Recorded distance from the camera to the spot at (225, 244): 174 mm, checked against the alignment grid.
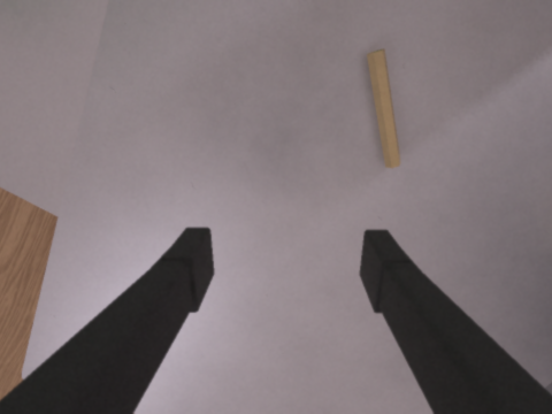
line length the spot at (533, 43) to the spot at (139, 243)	226 mm
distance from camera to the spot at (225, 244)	174 mm
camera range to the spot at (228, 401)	232 mm
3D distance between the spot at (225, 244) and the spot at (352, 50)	121 mm
